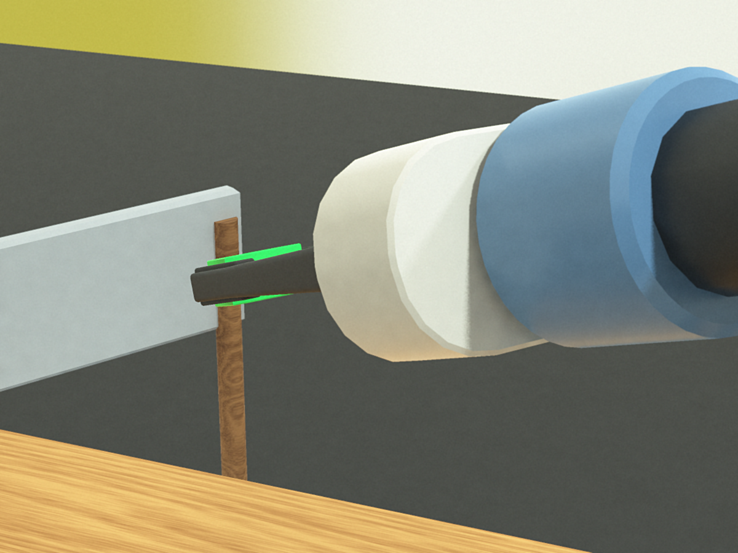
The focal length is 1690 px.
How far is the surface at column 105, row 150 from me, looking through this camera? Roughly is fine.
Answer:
Its depth is about 5 m.
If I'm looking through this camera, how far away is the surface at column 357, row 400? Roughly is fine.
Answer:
3.3 m.
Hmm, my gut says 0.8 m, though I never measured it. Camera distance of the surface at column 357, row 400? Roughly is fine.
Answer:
Depth: 3.3 m.
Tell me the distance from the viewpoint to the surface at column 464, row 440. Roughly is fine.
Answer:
Around 3.1 m.
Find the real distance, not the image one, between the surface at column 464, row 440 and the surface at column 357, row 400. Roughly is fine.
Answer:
Somewhere around 0.3 m.
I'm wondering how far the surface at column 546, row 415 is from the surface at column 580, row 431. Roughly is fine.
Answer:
Around 0.1 m.
